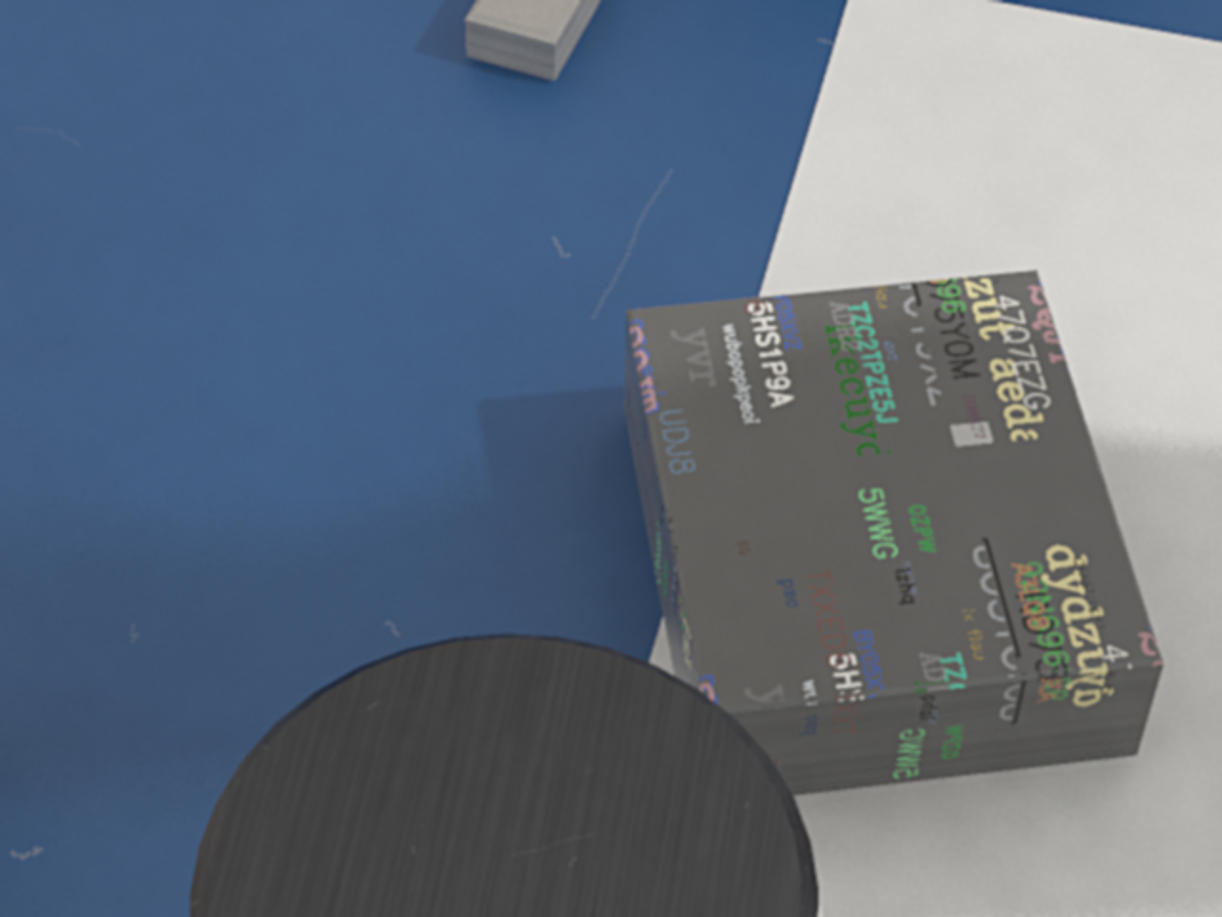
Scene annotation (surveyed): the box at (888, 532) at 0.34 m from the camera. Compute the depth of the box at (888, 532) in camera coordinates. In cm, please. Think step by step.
Depth = 34.0 cm (given)
No estimate is needed, so the answer is 34.0 cm.
